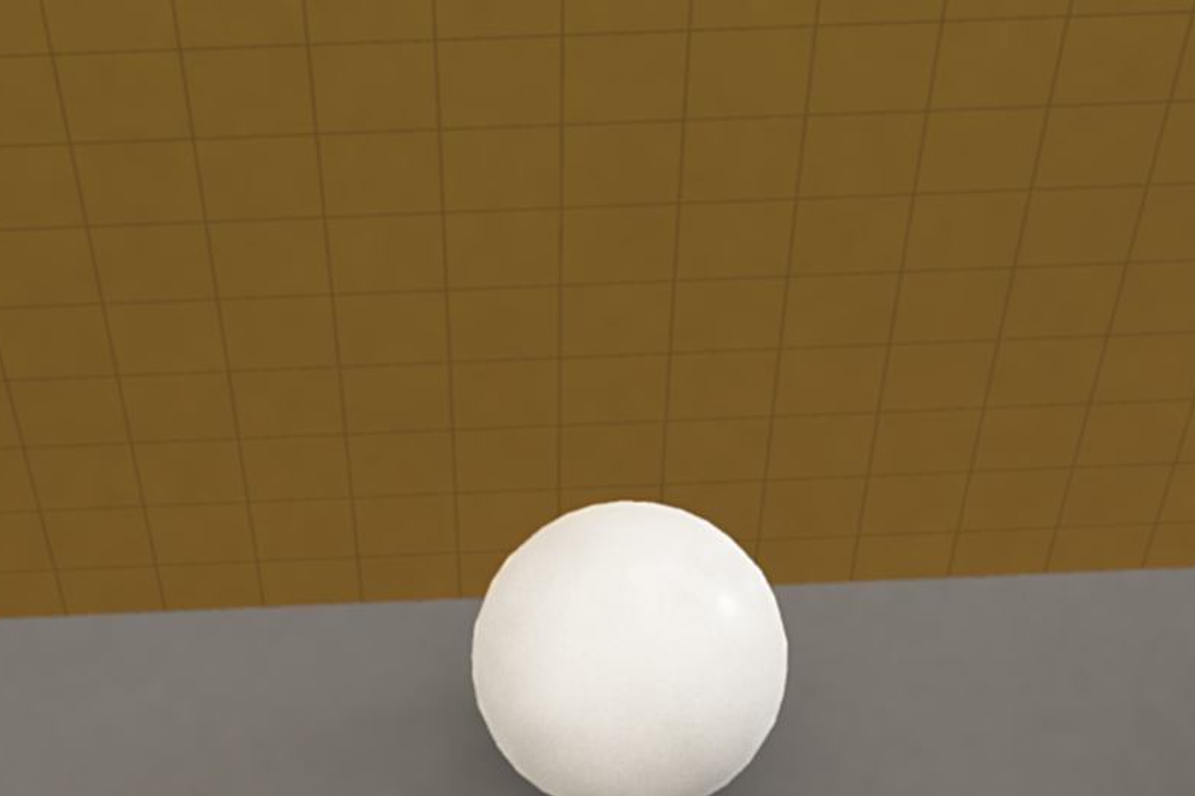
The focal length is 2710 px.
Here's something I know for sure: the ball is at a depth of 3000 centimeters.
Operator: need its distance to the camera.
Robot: It looks closer to 50 centimeters, so I'd double-check that 3000 centimeters.
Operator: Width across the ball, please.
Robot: About 6 centimeters.
